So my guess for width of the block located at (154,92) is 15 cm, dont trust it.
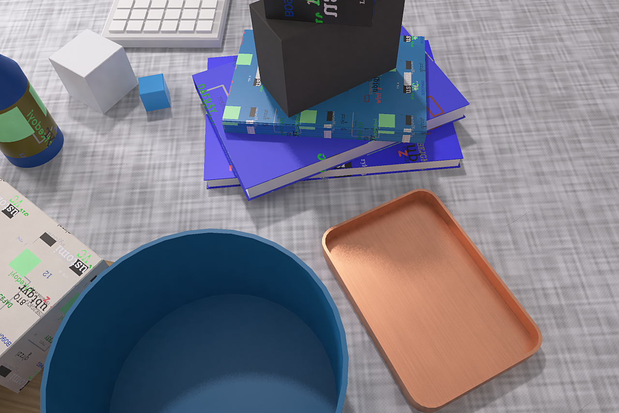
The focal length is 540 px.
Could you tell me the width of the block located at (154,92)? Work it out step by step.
Distance from the camera ≈ 51.4 cm
Endpoints: (140, 95), (168, 89)
Size in the image = sqrt((168 - 140)^2 + (95 - 89)^2) = 29 px
Real size = distance from the camera * size in the image / focal length = 51.4 * 29 / 540 = 2.8 cm
